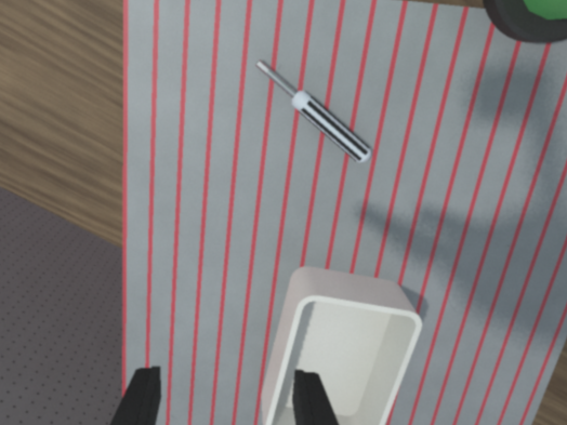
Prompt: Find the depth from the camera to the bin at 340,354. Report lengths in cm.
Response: 45 centimeters

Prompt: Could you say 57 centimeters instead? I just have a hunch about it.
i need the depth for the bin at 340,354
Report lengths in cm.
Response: 45 centimeters

